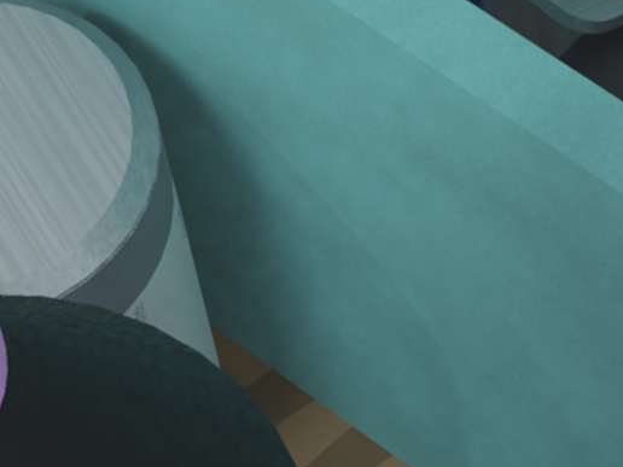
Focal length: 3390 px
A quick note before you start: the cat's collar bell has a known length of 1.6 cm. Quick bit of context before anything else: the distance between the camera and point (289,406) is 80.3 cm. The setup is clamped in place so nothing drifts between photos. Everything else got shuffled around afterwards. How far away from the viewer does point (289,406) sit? 80.3 cm.
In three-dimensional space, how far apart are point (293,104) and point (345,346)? About 10.2 cm.
